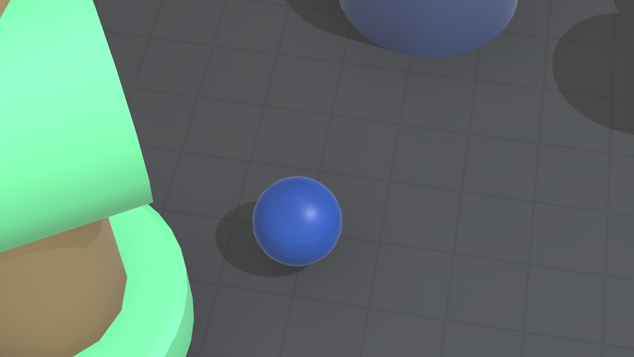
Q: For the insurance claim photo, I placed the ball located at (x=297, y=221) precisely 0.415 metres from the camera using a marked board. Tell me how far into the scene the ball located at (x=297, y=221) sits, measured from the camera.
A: 0.415 metres
